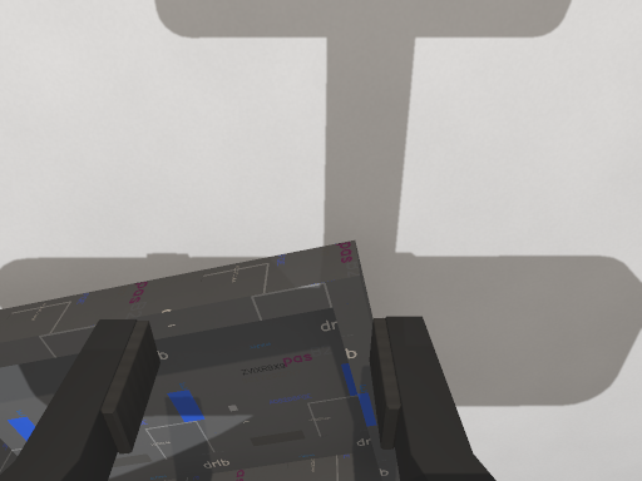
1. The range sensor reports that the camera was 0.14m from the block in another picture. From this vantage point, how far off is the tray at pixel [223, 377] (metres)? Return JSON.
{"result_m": 0.138}
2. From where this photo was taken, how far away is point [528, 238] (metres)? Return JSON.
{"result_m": 0.116}
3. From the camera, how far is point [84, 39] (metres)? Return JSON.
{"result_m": 0.091}
